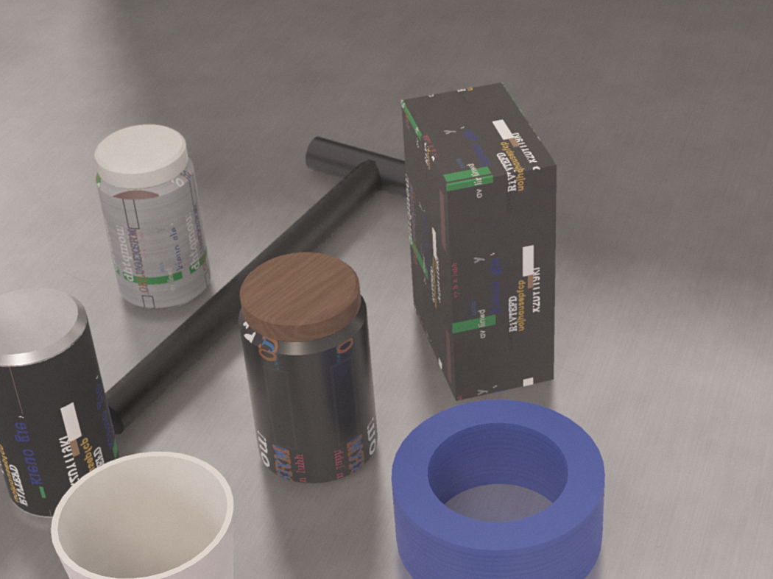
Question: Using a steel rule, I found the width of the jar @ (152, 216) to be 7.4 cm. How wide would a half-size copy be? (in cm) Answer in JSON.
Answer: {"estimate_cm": 3.7}

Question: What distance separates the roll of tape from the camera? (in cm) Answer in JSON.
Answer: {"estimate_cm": 101.3}

